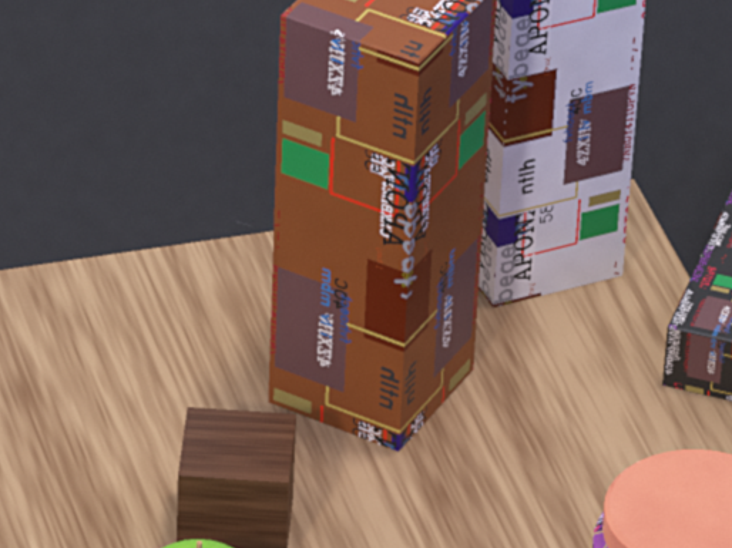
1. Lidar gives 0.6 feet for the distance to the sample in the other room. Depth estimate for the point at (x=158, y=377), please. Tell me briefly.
Roughly 7.8 feet.
